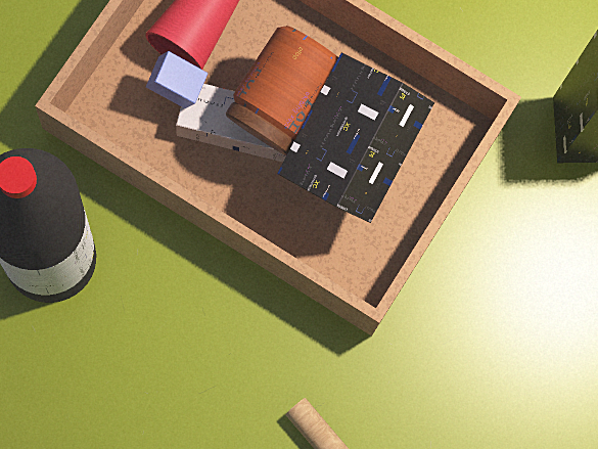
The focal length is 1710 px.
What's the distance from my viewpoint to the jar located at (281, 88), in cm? ~156 centimeters
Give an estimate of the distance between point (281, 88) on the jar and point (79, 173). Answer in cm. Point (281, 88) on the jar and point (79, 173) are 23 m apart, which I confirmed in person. That 23 m doesn't fit this picture. I'd estimate 23 centimeters.
